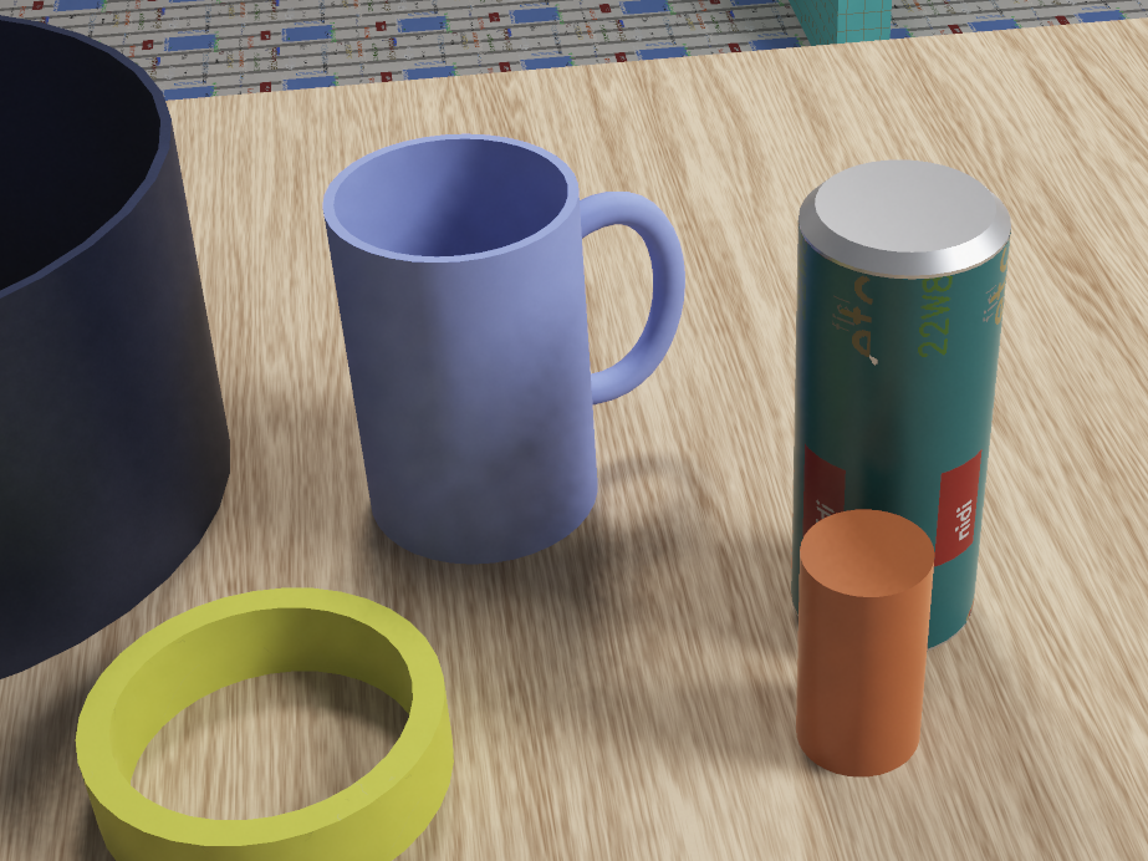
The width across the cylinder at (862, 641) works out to 32 mm.
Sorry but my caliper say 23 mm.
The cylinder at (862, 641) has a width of 23 mm.
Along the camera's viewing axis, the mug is 371 mm out.
